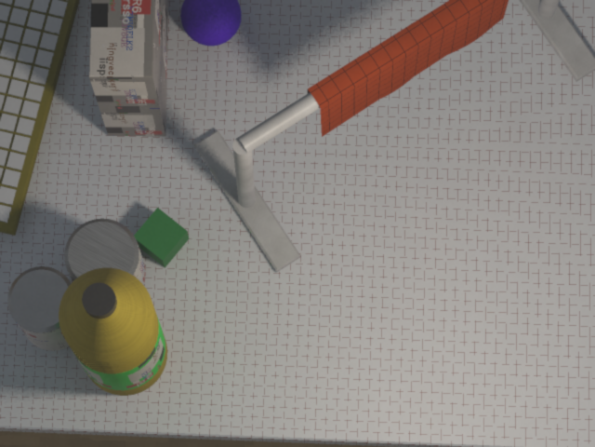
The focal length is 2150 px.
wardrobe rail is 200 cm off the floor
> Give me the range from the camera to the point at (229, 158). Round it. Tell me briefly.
The camera is 224 cm from the point at (229, 158).
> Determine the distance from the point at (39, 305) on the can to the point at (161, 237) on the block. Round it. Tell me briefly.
About 16 cm.
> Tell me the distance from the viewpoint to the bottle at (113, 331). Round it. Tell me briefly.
I'd estimate 194 cm.
